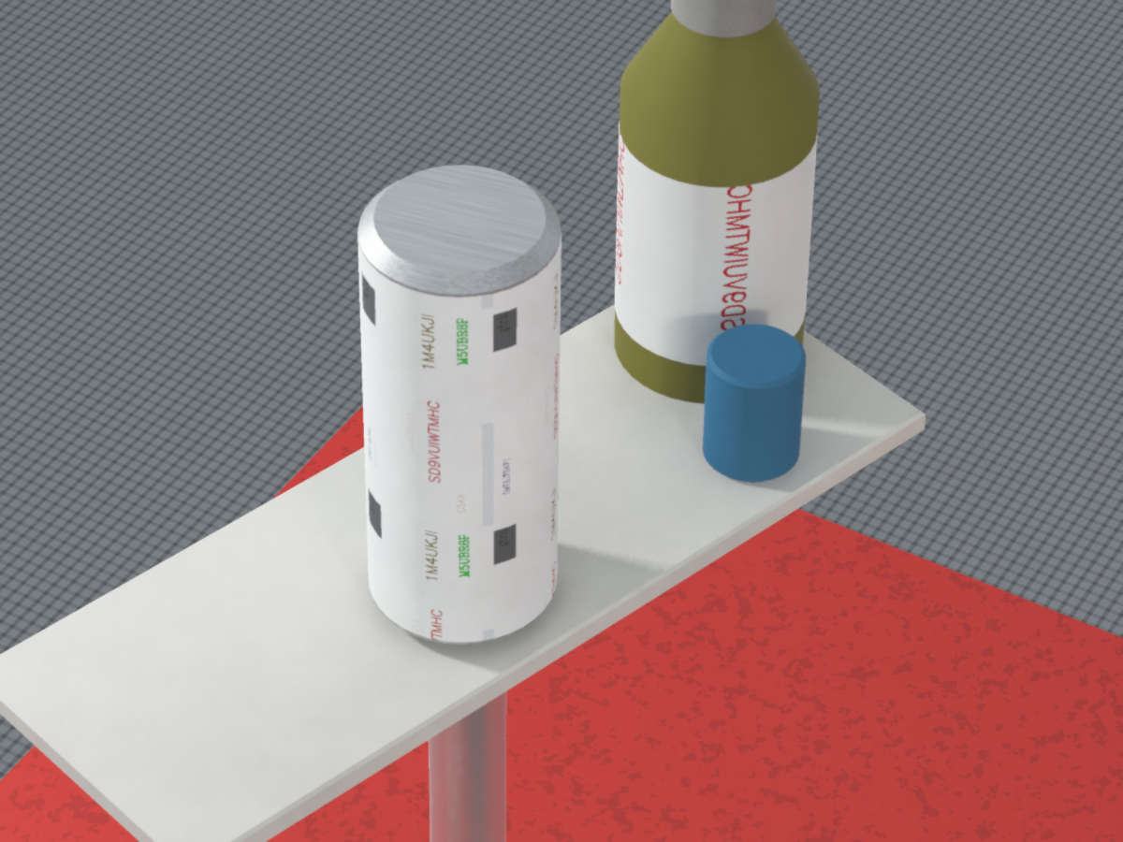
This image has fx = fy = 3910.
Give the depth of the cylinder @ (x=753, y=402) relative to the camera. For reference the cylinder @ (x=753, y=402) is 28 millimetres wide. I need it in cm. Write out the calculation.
Real size = 2.8 cm, as given
Opposite edges: (705, 400), (802, 405)
Size in the image = √((802 - 705)² + (405 - 400)²) = 97 px
Distance from the camera = focal length × real size / size in the image = 3910 × 2.8 / 97 = 112.9 cm
